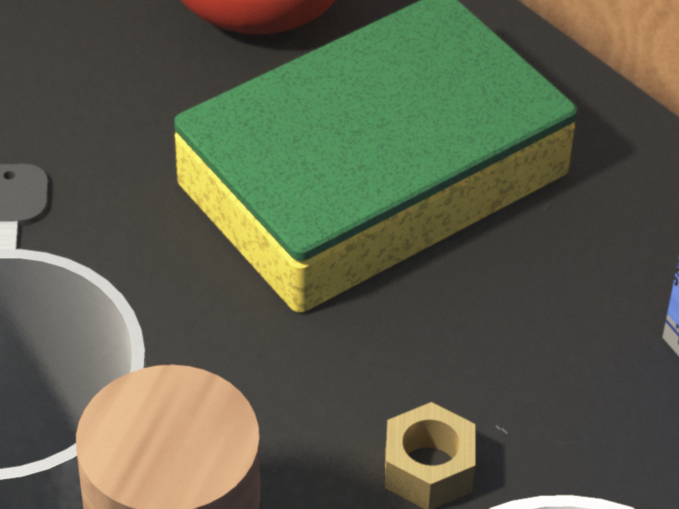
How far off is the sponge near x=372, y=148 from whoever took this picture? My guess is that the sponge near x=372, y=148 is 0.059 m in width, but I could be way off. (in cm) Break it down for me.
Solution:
Actual size ≈ 7.8 cm
Edges: (325, 45), (430, 244)
Apparent size = √((430 - 325)² + (244 - 45)²) = 225 px
Focal length ≈ 2110 px
Distance from the camera = focal length · actual size / apparent size = 2110 · 7.8 / 225 = 73.1 cm
